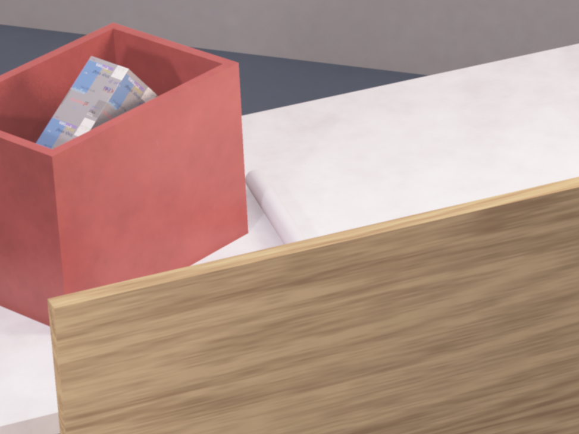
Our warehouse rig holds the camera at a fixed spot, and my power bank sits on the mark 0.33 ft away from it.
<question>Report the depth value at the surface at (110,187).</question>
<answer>about 10.7 ft</answer>
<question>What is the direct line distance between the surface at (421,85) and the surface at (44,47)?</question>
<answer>about 8.2 ft</answer>
